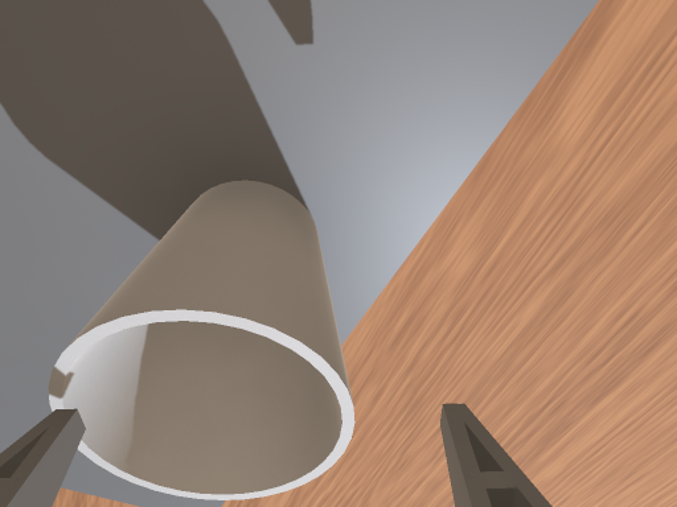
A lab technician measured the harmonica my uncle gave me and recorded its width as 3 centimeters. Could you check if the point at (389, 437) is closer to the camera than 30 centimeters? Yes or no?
Yes.
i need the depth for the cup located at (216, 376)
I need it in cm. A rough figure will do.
Roughly 16 centimeters.
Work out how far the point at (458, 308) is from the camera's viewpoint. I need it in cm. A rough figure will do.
Roughly 20 centimeters.
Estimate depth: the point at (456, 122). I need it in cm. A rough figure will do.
Roughly 16 centimeters.
